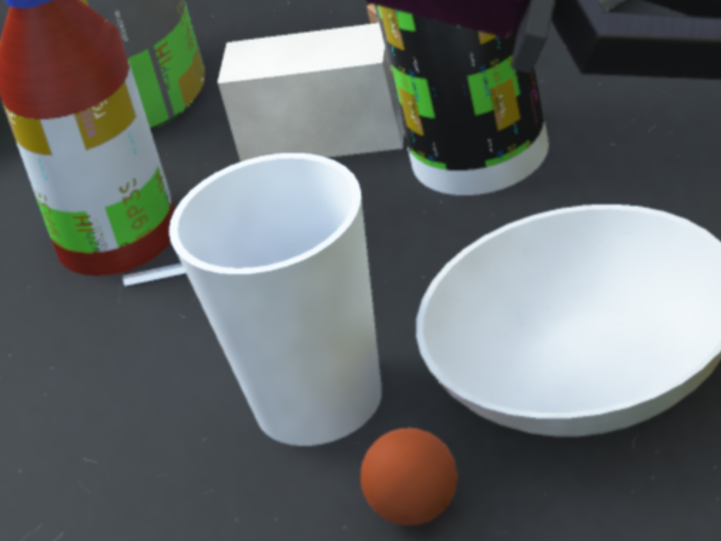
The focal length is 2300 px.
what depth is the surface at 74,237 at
1.126 metres
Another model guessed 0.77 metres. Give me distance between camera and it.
1.126 metres
